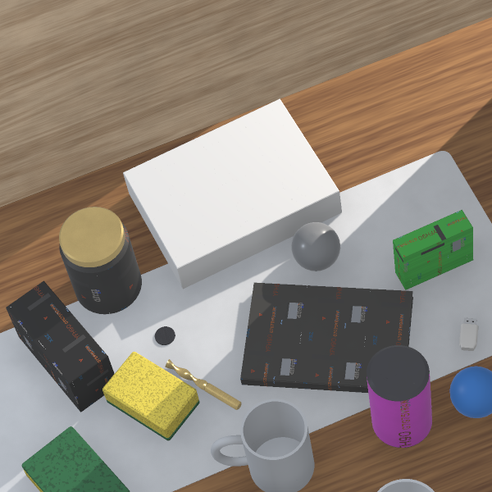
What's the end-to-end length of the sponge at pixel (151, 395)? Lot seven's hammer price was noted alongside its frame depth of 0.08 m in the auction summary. ~0.1 m
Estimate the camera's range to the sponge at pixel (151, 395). ~2.08 m
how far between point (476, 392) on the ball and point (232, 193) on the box ~0.38 m
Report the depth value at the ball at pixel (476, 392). ~2.01 m
